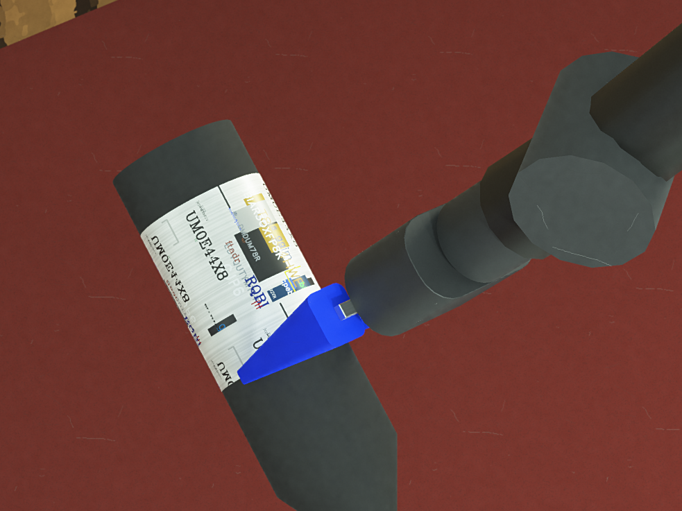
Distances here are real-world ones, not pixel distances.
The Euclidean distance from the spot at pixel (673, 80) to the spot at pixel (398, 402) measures 67 inches.
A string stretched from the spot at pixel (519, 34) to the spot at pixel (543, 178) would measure 85 inches.
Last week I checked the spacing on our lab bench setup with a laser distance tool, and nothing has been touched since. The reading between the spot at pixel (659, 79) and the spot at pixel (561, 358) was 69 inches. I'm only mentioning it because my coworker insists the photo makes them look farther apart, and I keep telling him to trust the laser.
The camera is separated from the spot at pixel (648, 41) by 132 inches.
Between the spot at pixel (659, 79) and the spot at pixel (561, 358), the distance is 69 inches.
